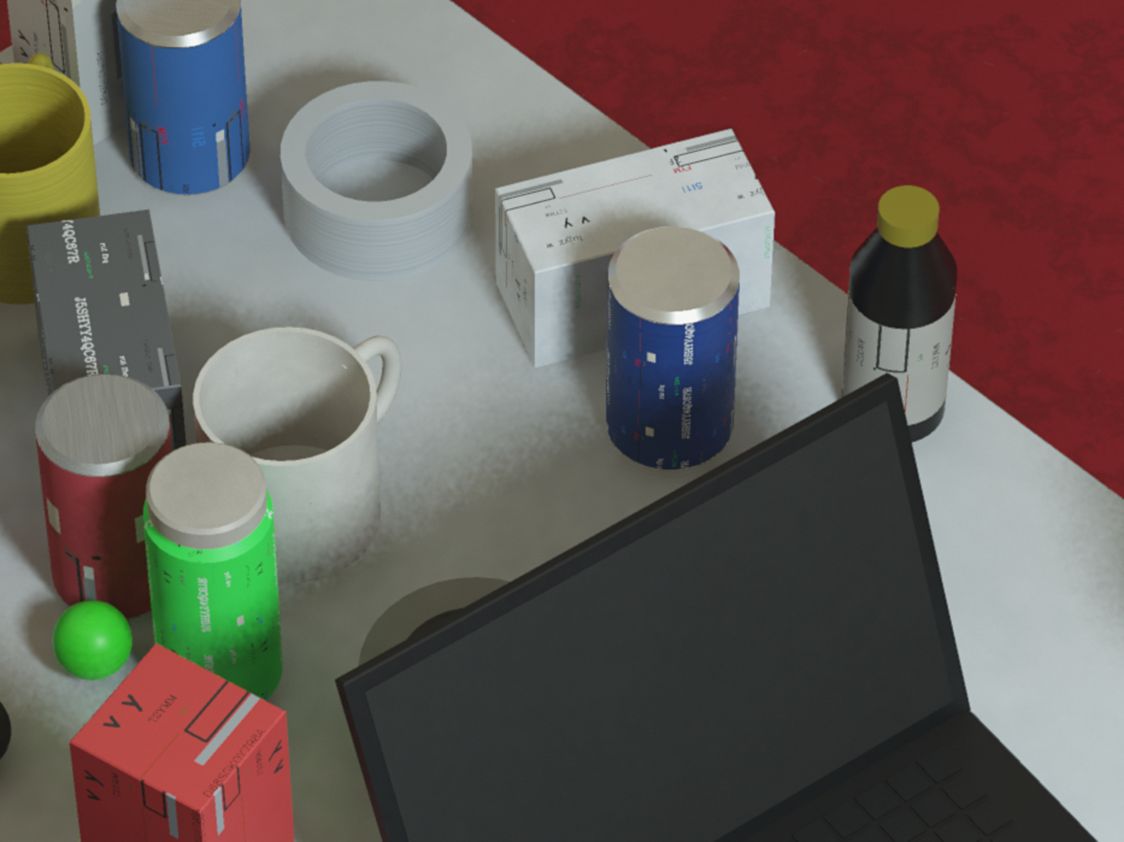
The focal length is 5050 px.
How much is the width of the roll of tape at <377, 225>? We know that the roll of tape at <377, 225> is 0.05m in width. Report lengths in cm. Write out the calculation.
Physical span = 5.0 cm (your figure)
There's nothing to calculate: the width is 5.0 cm.
